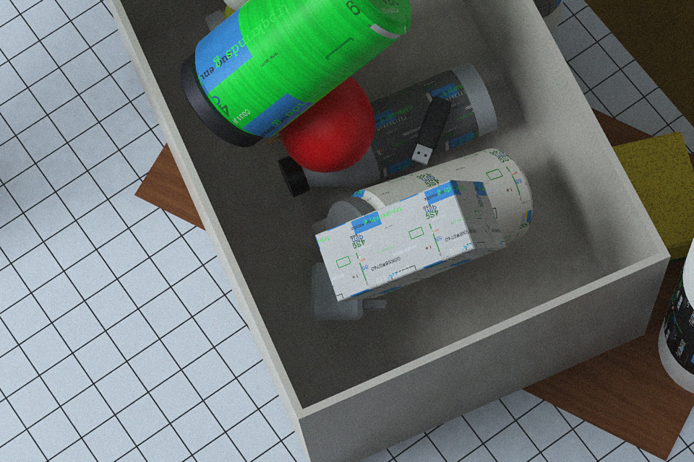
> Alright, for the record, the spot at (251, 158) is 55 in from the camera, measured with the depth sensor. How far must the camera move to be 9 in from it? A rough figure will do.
It works out to 46 in.
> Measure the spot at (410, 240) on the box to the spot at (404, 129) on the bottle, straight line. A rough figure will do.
It comes to 8 in.
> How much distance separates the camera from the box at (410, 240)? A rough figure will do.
The depth is 45 in.
